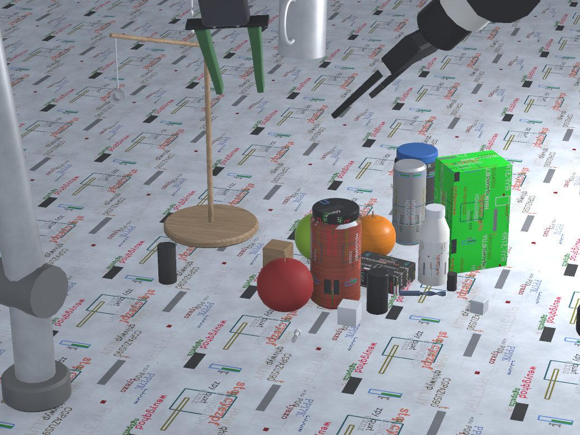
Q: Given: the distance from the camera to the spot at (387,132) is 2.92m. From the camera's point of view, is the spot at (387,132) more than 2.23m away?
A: yes
